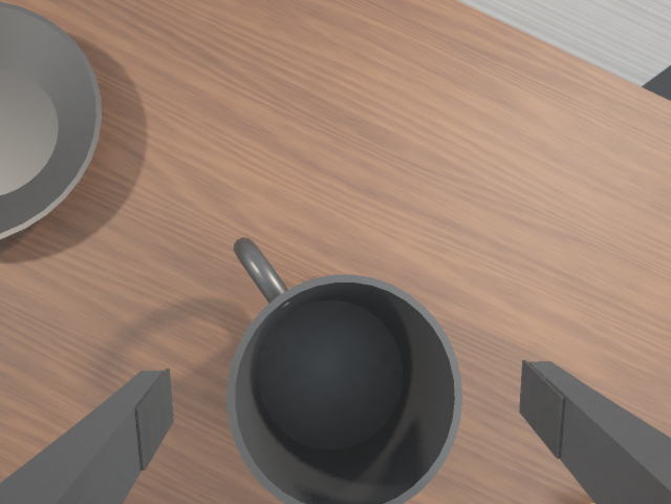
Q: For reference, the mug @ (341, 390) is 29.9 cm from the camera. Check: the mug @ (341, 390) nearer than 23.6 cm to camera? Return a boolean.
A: false
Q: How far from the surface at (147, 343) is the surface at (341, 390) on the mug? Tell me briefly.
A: 12.7 cm
